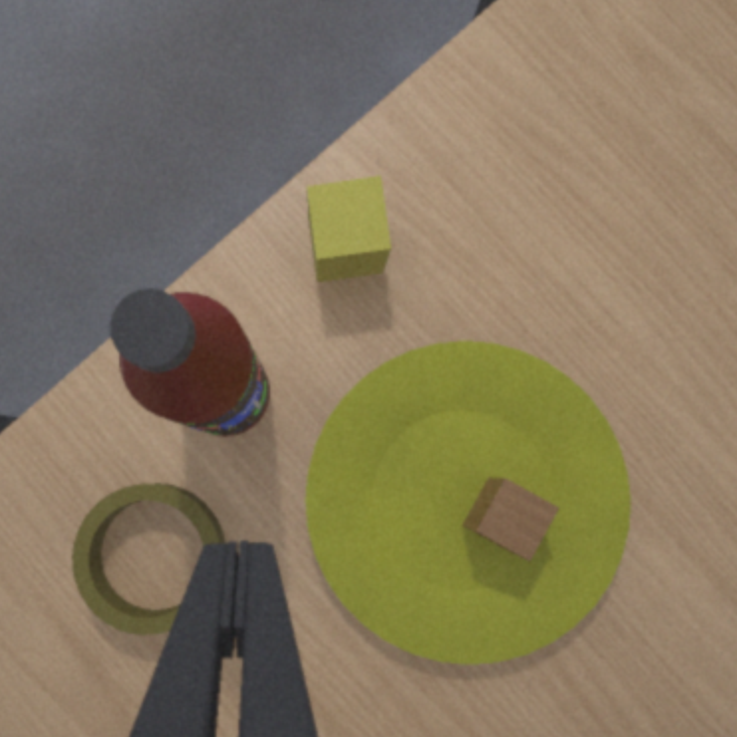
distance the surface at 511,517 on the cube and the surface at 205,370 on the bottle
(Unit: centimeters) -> Around 21.5 cm.
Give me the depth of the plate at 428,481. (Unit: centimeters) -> Around 40.5 cm.
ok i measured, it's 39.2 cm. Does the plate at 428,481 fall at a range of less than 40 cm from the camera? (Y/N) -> Y.
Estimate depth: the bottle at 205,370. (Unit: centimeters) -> Around 24.5 cm.
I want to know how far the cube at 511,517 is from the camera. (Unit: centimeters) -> Around 35.7 cm.
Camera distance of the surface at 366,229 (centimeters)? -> Around 37.4 cm.
